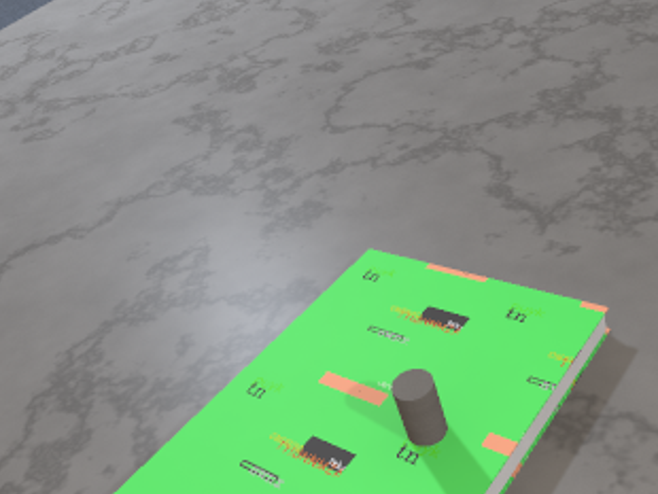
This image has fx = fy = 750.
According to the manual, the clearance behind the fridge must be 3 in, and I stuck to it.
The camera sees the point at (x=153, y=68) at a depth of 37.3 in.
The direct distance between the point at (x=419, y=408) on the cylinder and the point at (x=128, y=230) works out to 14.7 in.
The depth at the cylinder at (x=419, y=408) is 12.5 in.
